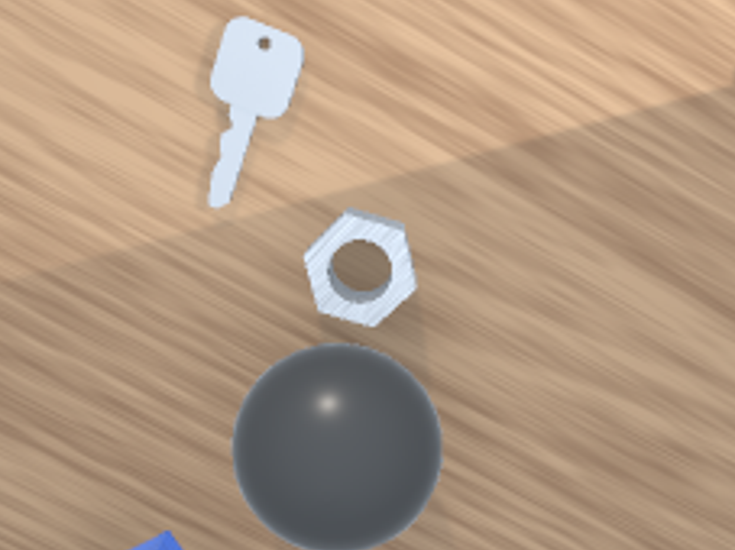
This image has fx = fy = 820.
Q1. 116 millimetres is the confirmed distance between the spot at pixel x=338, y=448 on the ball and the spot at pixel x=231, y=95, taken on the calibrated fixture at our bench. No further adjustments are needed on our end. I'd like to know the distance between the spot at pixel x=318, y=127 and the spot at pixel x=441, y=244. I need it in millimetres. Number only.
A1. 54

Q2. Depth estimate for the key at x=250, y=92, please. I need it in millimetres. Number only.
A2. 264

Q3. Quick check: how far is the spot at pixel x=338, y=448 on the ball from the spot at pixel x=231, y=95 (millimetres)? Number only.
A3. 116

